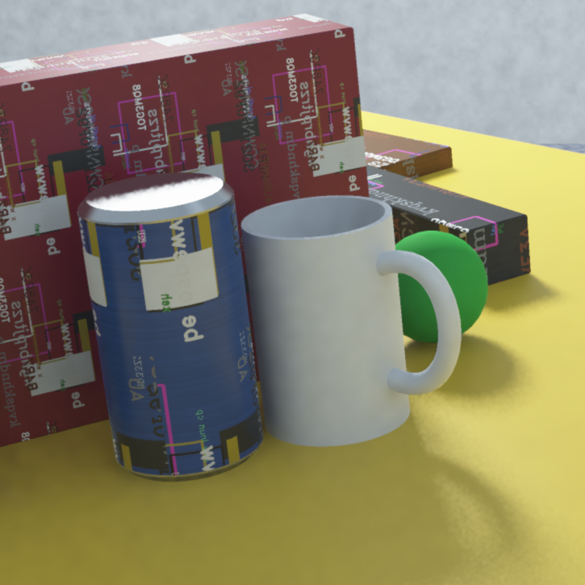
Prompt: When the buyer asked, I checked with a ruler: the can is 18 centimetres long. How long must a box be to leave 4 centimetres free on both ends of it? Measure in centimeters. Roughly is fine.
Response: 26 centimetres

